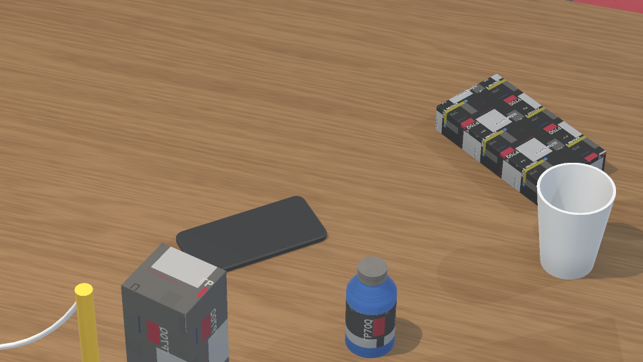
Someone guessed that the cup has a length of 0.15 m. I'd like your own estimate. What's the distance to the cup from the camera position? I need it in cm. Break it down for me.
Physical span ≈ 12.3 cm
Edges: (576, 163), (576, 278)
Span in pixels = 278 − 163 = 115 px
Focal length ≈ 2050 px
Depth = focal length × physical span / span in pixels = 2050 × 12.3 / 115 = 219.3 cm
